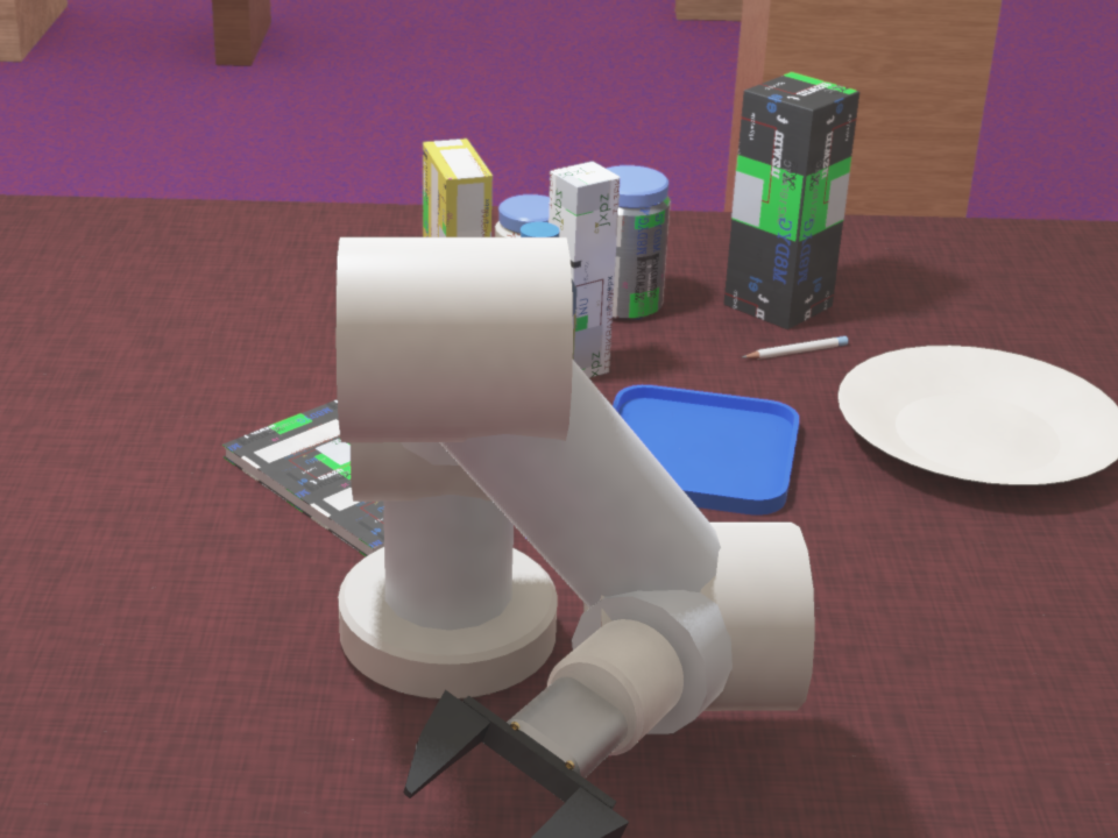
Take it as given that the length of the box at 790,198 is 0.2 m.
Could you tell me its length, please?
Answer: 0.2 m.
